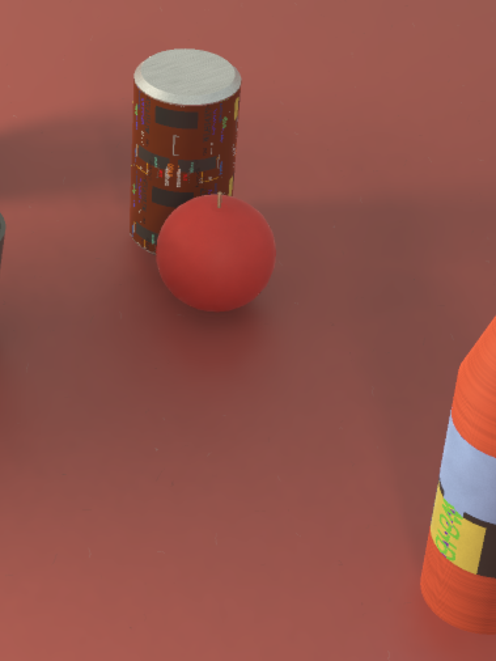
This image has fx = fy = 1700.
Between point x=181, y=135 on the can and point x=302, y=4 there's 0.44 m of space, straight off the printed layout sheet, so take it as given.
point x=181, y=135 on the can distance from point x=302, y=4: 0.44 m.
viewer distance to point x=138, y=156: 1.181 m.
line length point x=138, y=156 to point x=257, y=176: 0.158 m.
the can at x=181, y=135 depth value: 1.15 m.
